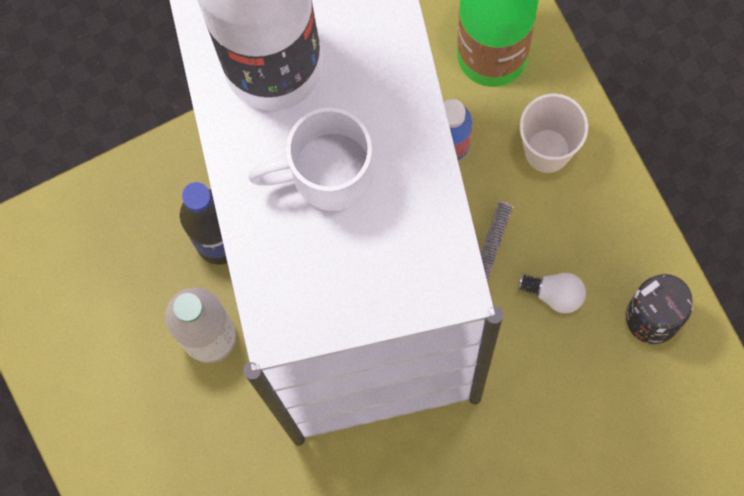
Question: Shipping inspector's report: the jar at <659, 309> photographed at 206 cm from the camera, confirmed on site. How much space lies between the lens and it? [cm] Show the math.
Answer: Depth: about 206.0 cm (given)
No estimate is needed, so the answer is 206.0 cm.
